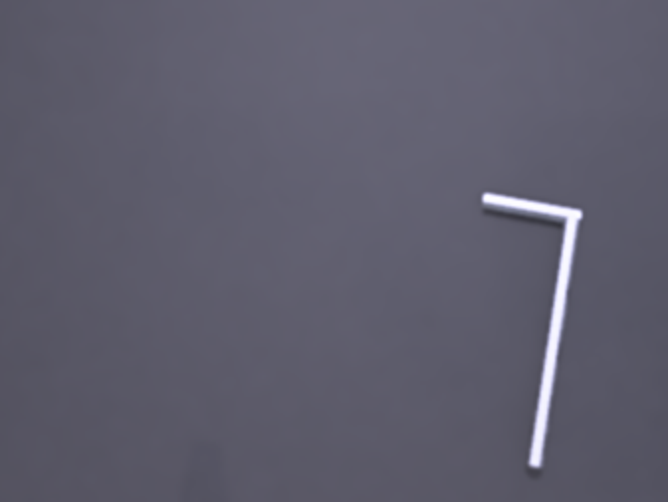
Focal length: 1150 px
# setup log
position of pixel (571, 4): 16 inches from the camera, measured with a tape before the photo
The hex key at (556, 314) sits 14 inches from the camera.
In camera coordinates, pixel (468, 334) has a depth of 14 inches.
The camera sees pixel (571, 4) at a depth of 16 inches.
